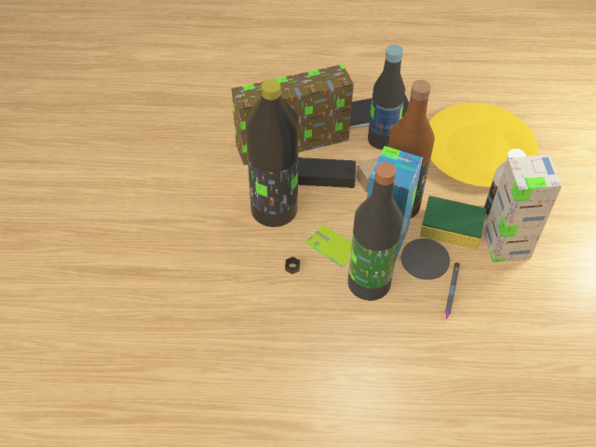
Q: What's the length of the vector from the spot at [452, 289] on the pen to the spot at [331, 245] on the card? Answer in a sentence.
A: A string stretched from the spot at [452, 289] on the pen to the spot at [331, 245] on the card would measure 0.8 feet.
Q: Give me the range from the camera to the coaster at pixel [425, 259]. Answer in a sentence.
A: In camera coordinates, the coaster at pixel [425, 259] has a depth of 4.6 feet.
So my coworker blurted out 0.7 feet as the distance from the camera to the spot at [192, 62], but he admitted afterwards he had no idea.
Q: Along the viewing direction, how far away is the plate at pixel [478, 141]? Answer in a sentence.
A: The camera depth at the plate at pixel [478, 141] is 5.2 feet.
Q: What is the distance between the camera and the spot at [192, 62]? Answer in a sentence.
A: The camera depth at the spot at [192, 62] is 5.6 feet.
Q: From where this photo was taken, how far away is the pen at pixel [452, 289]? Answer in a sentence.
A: Measured from the camera, the pen at pixel [452, 289] is 4.5 feet away.
